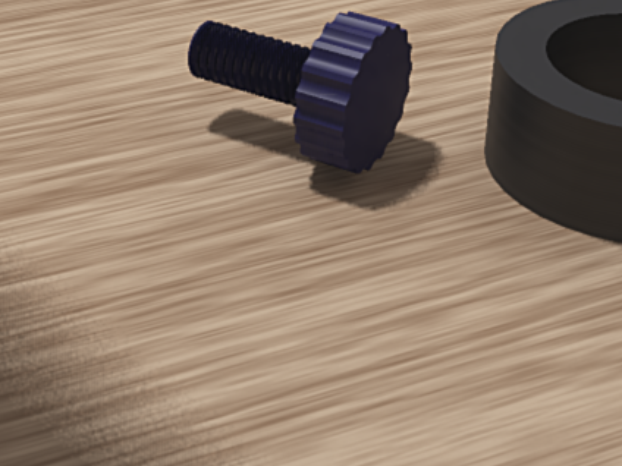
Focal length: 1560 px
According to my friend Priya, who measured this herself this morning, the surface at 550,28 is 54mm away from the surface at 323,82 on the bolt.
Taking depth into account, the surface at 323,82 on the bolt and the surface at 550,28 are 54mm apart.
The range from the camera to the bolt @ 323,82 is 306mm.
